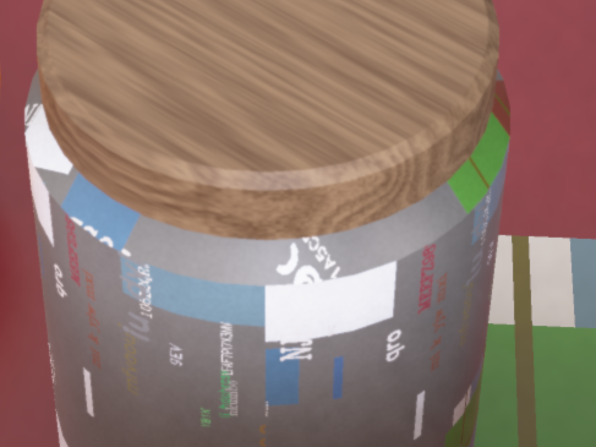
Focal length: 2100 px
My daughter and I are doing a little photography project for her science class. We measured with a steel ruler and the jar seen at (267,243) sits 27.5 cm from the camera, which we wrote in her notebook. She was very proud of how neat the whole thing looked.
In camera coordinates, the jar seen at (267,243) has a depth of 27.5 cm.
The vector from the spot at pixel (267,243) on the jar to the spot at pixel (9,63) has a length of 16.9 cm.
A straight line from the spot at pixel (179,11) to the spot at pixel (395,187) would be 4.1 cm long.
